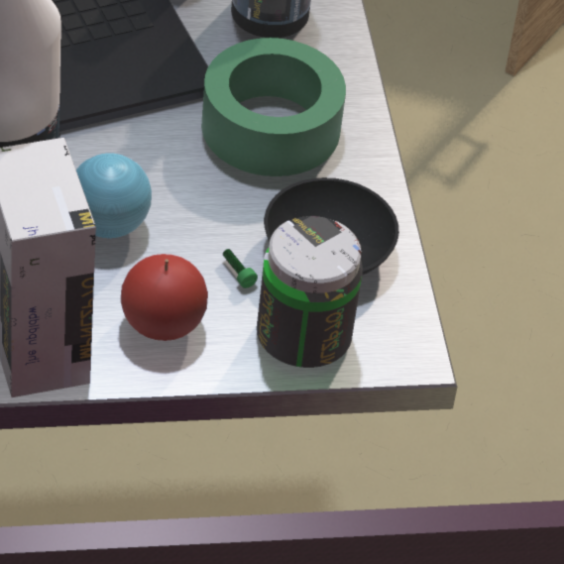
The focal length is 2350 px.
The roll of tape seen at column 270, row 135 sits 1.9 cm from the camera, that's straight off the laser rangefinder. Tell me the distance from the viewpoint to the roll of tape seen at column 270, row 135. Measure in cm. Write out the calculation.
1.9 cm can't be right, so I'll go by the picture.
Actual size ≈ 11.2 cm
Edges: (203, 100), (342, 113)
Size in the image = √((342 - 203)² + (113 - 100)²) = 140 px
Depth = focal length × actual size / size in the image = 2350 × 11.2 / 140 = 188.0 cm
